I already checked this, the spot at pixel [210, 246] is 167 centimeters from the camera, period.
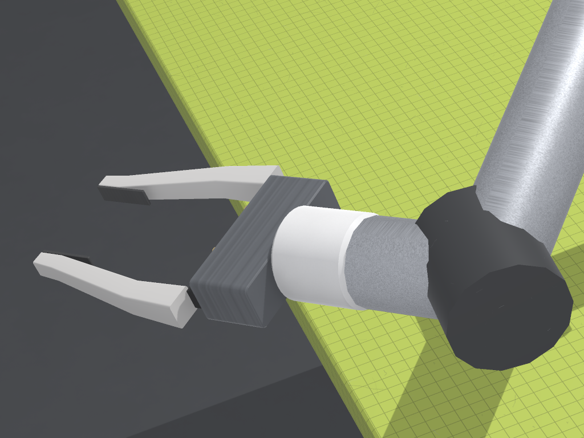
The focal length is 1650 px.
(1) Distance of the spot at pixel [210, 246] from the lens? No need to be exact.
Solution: 167 centimeters
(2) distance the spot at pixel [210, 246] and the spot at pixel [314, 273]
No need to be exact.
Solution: 103 centimeters
